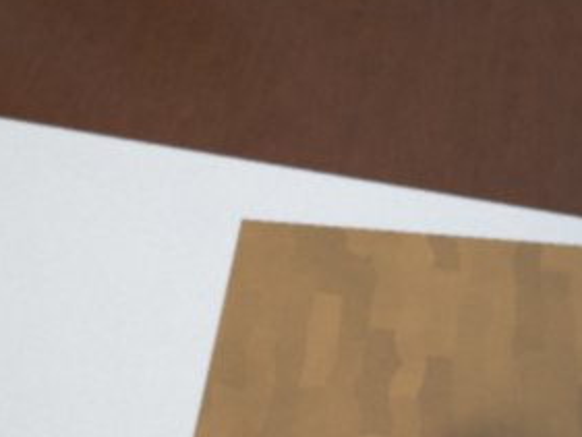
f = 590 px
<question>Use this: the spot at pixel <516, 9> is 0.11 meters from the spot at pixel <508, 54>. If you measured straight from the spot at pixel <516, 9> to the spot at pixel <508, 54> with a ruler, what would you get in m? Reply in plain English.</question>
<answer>0.11 metres</answer>
